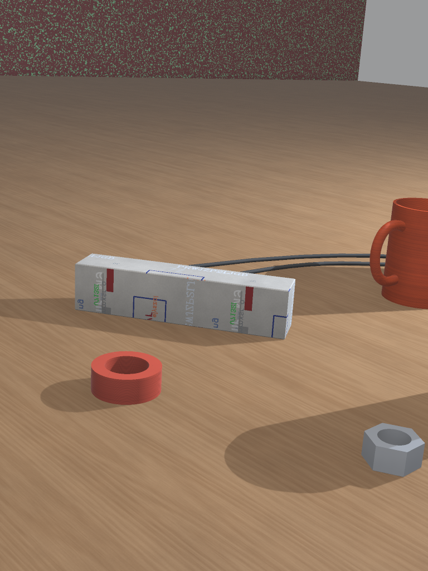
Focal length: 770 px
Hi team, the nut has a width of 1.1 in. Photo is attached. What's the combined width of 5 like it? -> 5.5 in
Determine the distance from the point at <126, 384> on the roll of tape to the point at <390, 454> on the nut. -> about 5.6 in
